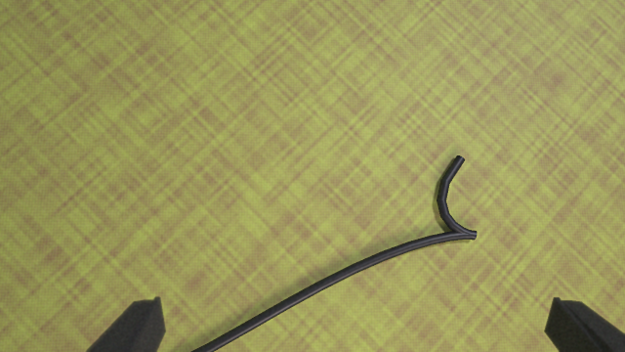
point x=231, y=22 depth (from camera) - 19.6 cm
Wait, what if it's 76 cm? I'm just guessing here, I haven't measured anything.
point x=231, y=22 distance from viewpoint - 19.6 cm
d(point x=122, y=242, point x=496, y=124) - 18.4 cm
